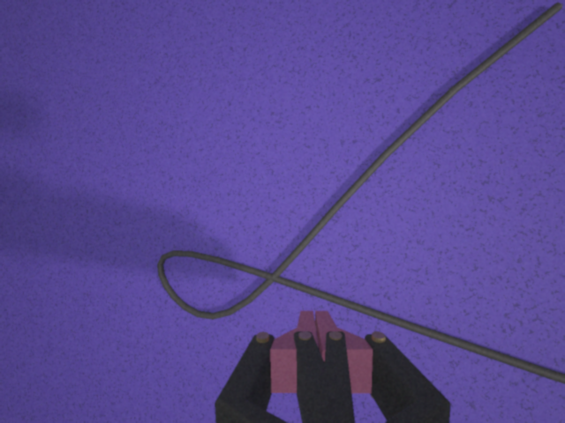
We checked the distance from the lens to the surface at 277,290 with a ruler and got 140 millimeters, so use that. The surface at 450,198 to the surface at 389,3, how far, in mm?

102 millimeters.

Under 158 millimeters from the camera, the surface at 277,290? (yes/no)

Yes.

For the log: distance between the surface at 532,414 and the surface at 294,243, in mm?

116 millimeters.

